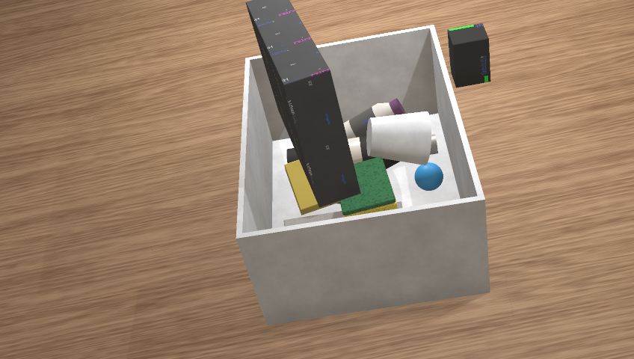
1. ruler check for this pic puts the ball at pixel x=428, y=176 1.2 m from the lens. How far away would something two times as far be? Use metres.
2.4 m
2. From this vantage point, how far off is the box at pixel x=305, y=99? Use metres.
0.964 m
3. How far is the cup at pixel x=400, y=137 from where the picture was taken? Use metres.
1.105 m
